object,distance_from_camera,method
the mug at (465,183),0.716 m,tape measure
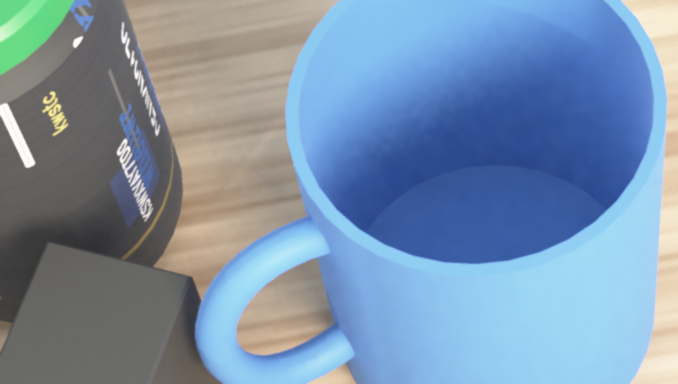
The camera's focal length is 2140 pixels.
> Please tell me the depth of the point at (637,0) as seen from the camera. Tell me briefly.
0.749 m.
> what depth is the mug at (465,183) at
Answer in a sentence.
The depth is 0.716 m.
